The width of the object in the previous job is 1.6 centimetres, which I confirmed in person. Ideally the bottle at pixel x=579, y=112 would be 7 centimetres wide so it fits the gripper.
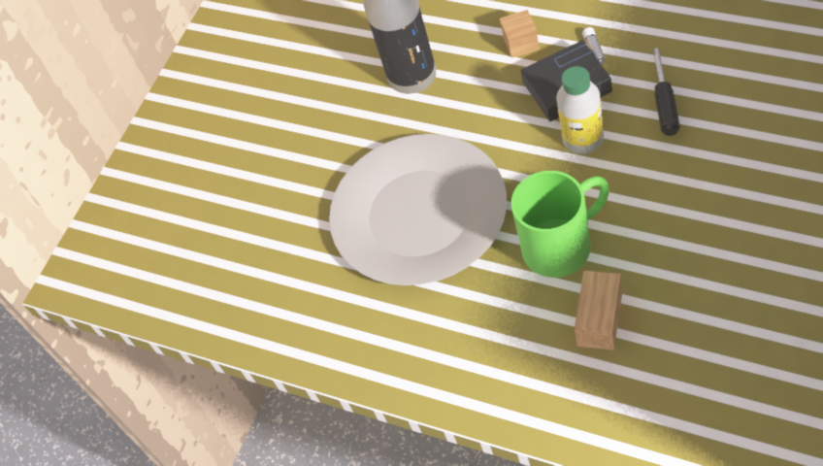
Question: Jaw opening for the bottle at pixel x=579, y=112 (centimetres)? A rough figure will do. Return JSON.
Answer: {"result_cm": 4}

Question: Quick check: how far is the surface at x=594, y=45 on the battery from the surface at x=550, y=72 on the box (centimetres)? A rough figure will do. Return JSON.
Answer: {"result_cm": 7}

